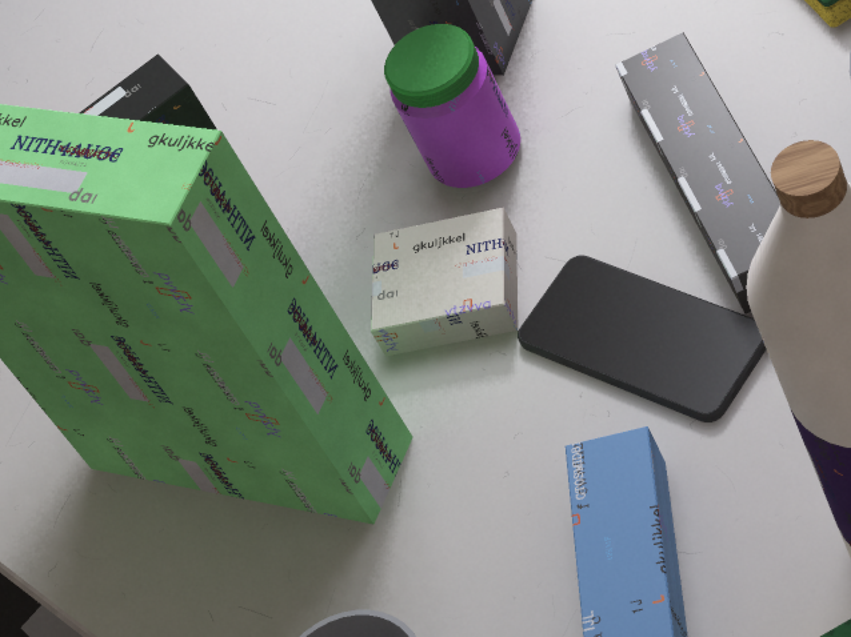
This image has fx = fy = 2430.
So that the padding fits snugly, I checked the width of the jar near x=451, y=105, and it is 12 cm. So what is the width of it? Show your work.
Physical size = 12.0 cm, as given
No estimate is needed, so the answer is 12.0 cm.
